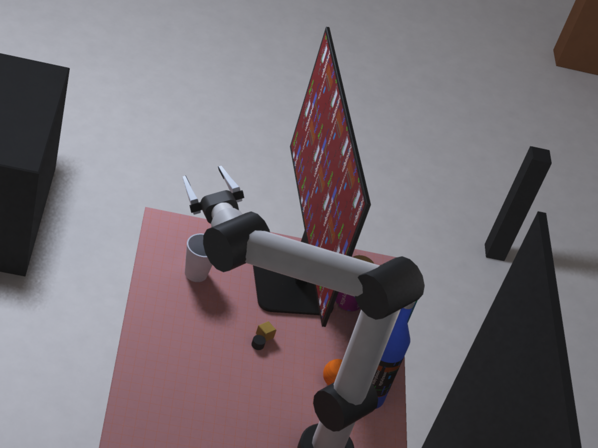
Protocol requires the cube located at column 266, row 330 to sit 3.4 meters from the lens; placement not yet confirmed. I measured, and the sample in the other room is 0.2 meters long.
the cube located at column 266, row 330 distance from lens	2.7 meters
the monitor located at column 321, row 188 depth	2.7 meters
